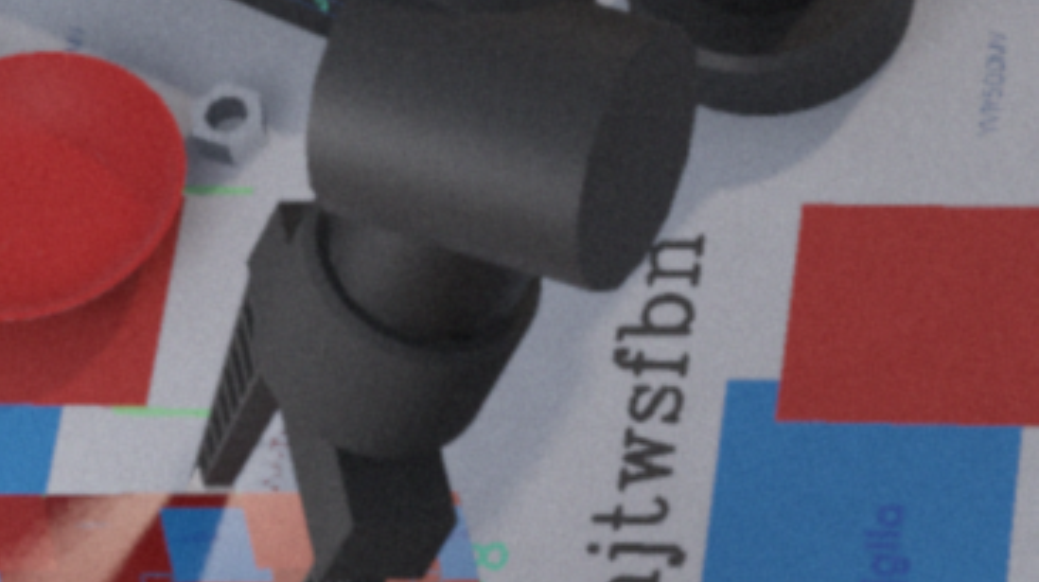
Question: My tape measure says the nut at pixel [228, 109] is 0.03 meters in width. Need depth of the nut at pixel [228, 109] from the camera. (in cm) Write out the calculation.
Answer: Real size ≈ 3.0 cm (your figure)
Opposite edges: (193, 128), (264, 121)
Size in pixels = √((264 − 193)² + (128 − 121)²) = 71 px
Focal length ≈ 6510 px
Depth = focal length × real size ÷ size in pixels = 6510 × 3.0 ÷ 71 = 275.1 cm
